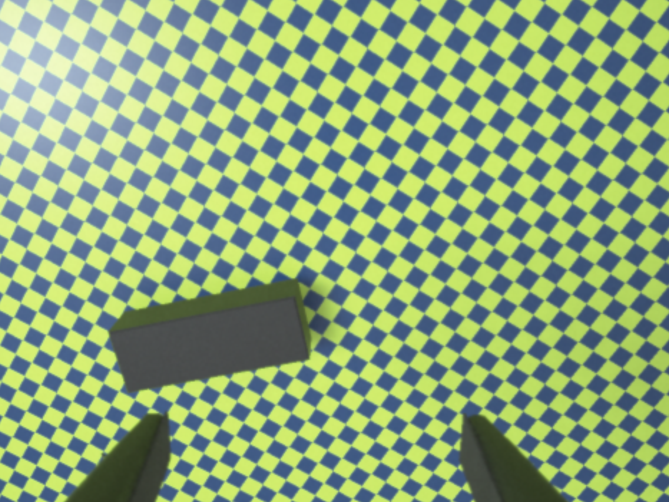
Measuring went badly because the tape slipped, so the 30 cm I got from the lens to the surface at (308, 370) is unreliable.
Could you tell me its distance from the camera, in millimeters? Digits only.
283
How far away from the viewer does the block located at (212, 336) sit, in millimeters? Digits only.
251
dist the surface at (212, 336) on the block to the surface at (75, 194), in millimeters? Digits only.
87
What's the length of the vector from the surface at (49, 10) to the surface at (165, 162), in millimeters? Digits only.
76
